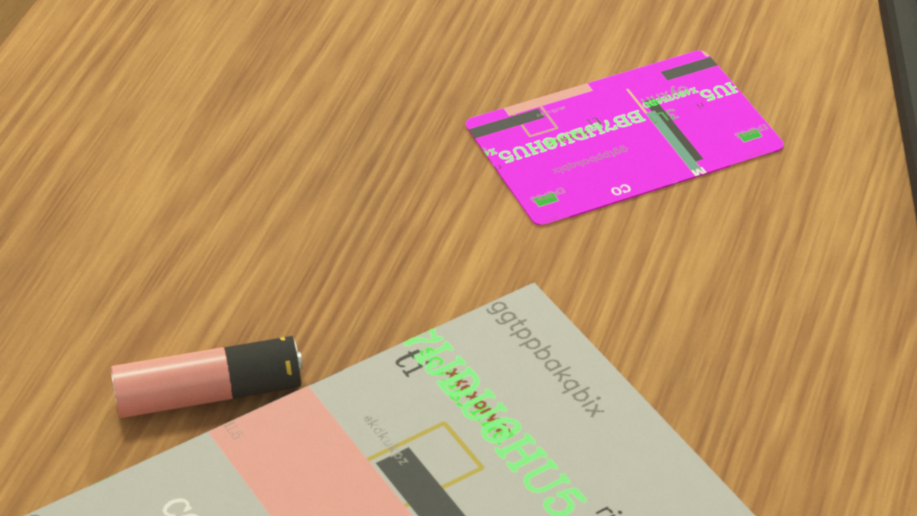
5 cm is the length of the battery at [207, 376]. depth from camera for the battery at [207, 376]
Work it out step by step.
Real size: about 5.0 cm, as given
Endpoints: (115, 392), (301, 360)
Size in pixels = sqrt((301 - 115)^2 + (392 - 360)^2) = 189 px
Focal length: about 2250 px
Distance from the camera = focal length * real size / size in pixels = 2250 * 5.0 / 189 = 59.5 cm
